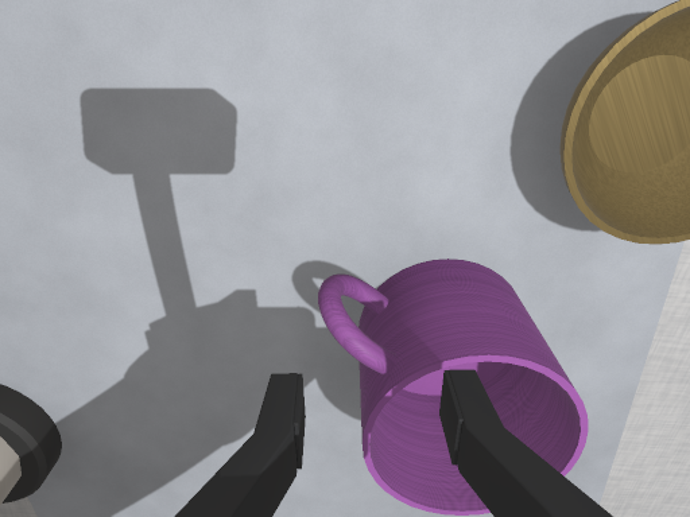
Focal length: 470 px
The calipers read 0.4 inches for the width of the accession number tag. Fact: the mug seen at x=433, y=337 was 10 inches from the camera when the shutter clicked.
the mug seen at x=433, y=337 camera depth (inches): 10
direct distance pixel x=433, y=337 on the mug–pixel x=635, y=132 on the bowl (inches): 6.9
